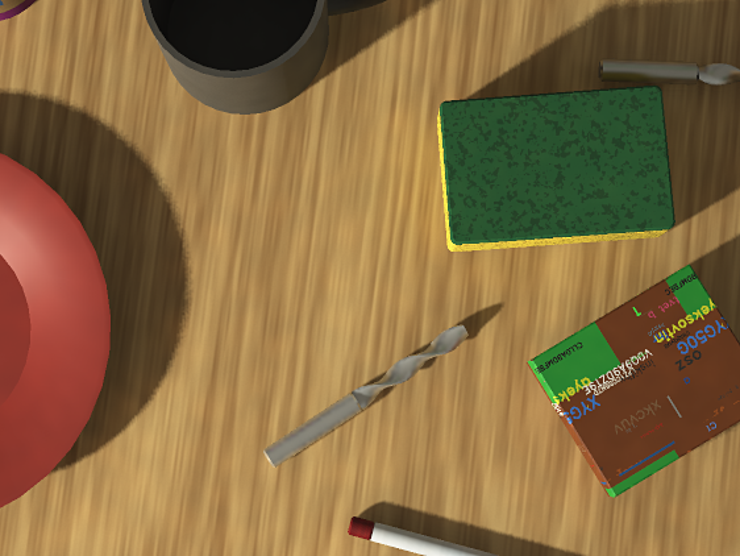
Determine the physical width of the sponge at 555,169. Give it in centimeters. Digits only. 6.6
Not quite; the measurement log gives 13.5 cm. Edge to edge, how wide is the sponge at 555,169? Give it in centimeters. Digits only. 13.5
